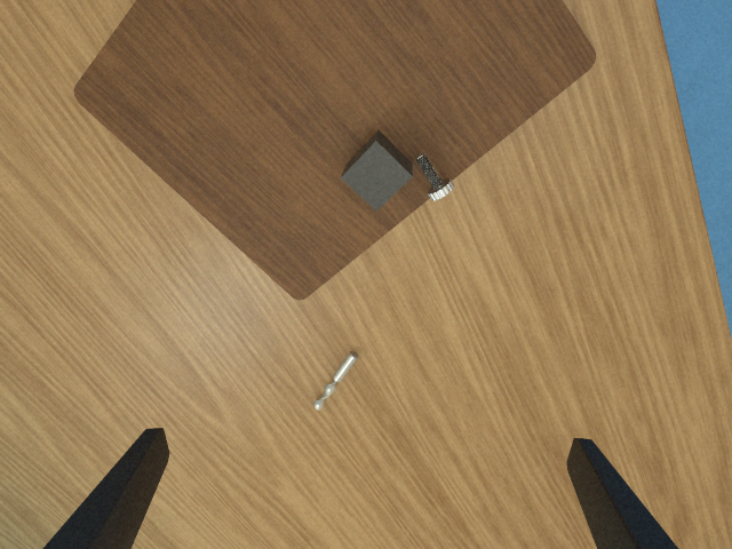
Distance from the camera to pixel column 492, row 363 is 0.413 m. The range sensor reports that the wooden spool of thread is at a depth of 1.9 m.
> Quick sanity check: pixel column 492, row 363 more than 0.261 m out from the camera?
yes
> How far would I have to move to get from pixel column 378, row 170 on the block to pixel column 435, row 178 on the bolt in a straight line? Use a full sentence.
The vector from pixel column 378, row 170 on the block to pixel column 435, row 178 on the bolt has a length of 0.045 m.
